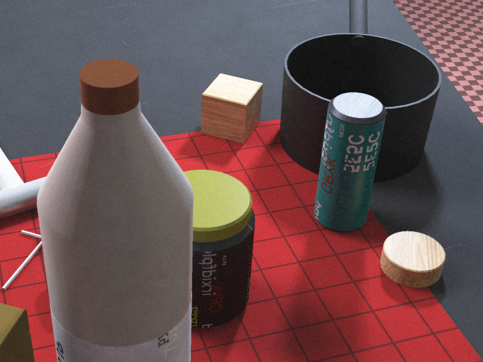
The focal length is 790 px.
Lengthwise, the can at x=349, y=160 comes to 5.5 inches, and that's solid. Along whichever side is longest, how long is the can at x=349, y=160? 5.5 inches
